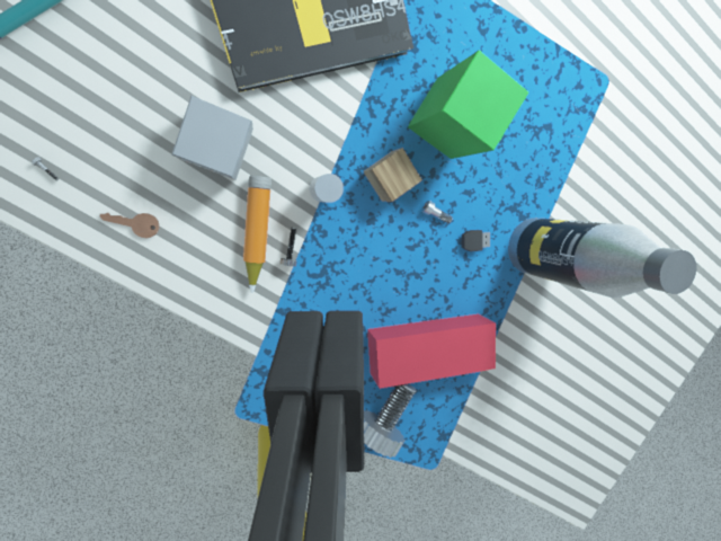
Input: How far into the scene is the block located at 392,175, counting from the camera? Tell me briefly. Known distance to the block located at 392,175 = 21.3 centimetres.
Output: 21.3 centimetres from the camera.
